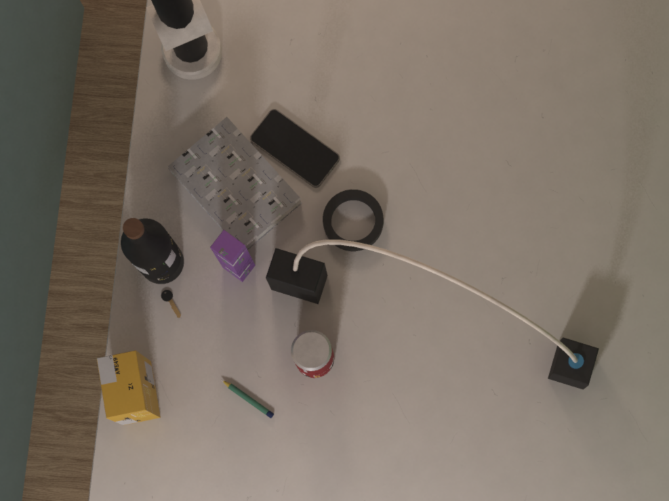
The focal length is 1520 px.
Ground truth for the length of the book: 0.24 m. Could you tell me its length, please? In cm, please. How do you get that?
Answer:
Physical size ≈ 24.0 cm (your figure)
No estimate is needed, so the answer is 24.0 cm.
